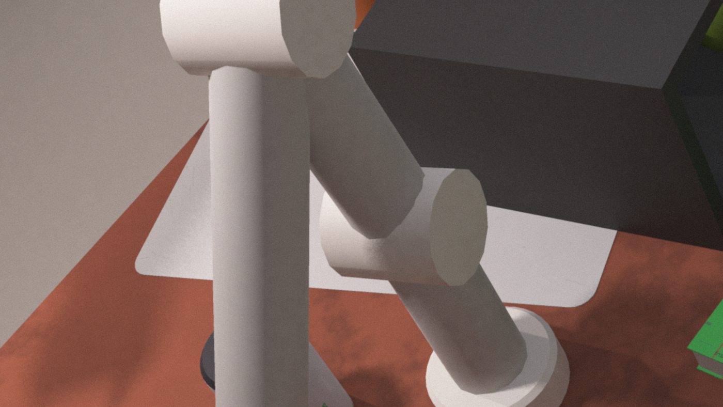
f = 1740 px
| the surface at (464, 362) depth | 46 in |
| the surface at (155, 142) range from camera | 111 in |
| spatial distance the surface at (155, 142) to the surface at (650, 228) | 65 in |
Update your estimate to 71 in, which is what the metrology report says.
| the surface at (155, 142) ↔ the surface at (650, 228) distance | 71 in |
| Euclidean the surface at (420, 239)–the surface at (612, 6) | 10 in |
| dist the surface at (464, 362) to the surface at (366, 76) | 10 in |
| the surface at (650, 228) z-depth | 53 in |
